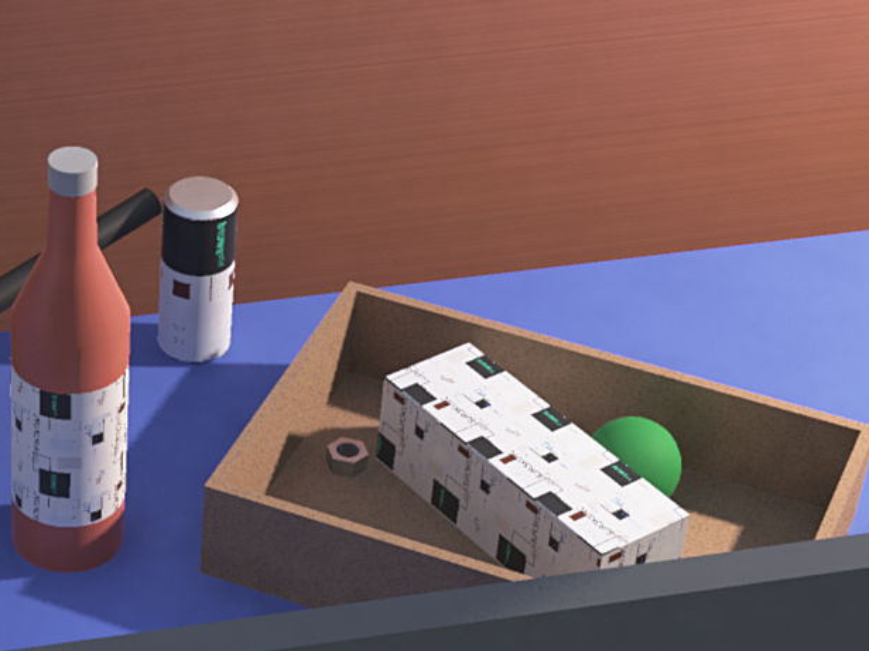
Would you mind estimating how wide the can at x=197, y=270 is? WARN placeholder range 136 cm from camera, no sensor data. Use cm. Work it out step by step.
Distance from the camera: about 197.7 cm
Endpoints: (162, 268), (232, 272)
Span in pixels = sqrt((232 - 162)^2 + (272 - 268)^2) = 70 px
Focal length: about 2760 px
Real span = distance from the camera * span in pixels / focal length = 197.7 * 70 / 2760 = 5.0 cm
